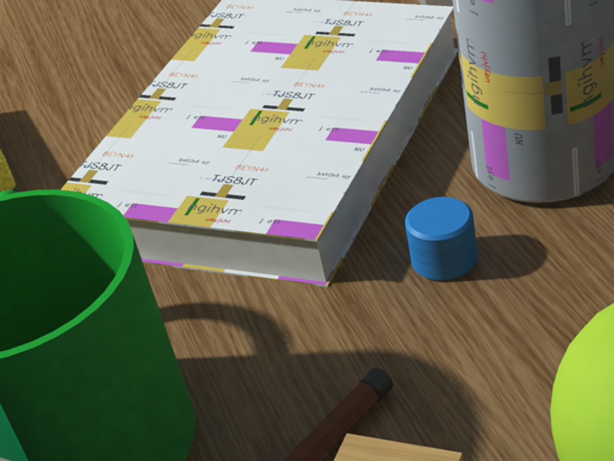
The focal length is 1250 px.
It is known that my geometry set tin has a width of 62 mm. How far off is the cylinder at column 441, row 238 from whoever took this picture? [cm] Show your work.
True span ≈ 2.7 cm
Endpoints: (408, 244), (475, 233)
Apparent span = √((475 − 408)² + (244 − 233)²) = 68 px
Distance = focal length × true span ÷ apparent span = 1250 × 2.7 ÷ 68 = 49.6 cm
